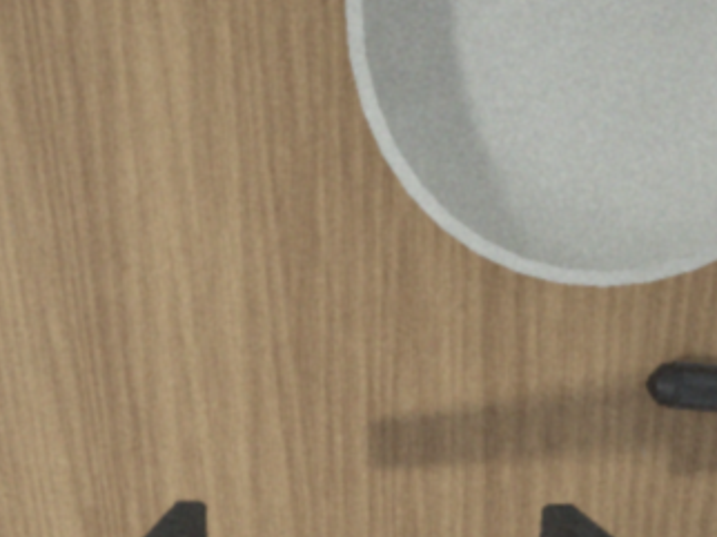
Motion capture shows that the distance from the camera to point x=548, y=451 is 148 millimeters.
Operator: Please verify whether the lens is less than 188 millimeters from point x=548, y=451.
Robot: yes
